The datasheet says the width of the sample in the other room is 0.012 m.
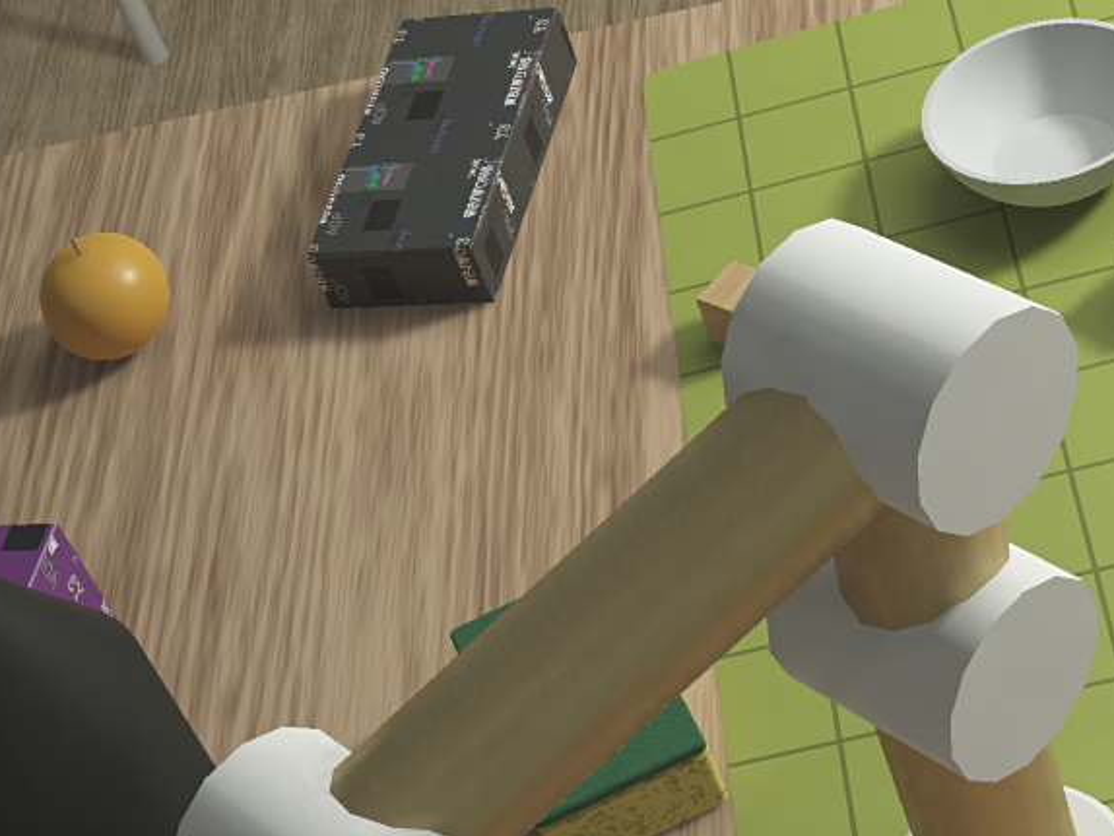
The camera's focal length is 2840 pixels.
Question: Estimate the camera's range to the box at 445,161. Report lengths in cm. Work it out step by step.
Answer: Physical span ~ 9.1 cm
Edge pixels: (359, 128), (533, 188)
Apparent span = sqrt((533 - 359)**2 + (188 - 128)**2) = 184 px
Distance = focal length * physical span / apparent span = 2840 * 9.1 / 184 = 140.5 cm
